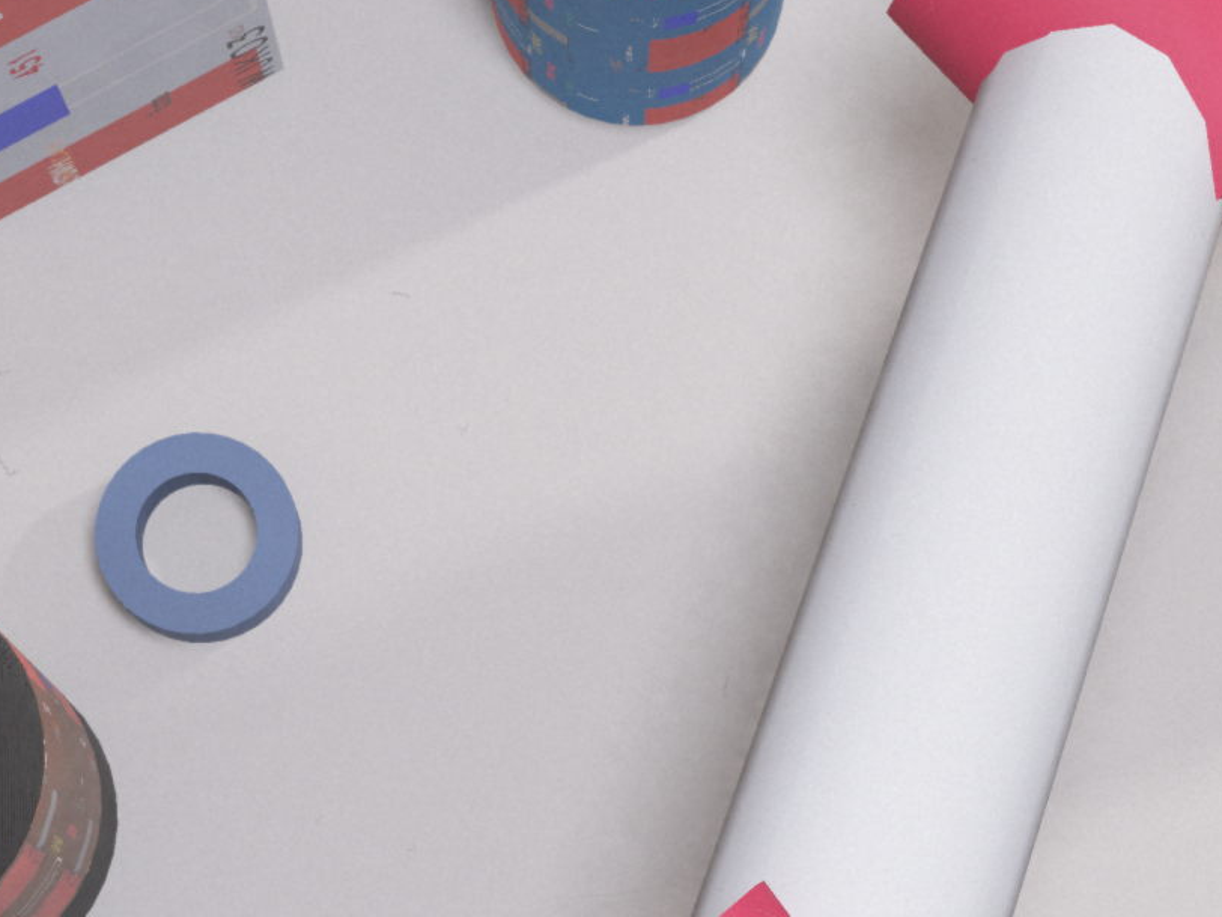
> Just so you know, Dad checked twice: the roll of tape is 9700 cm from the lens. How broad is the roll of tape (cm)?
5.3 cm, roughly.
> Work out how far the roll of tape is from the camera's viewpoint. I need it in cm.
I think there's been a mix-up: it looks like 110.1 cm, not 9700 cm.
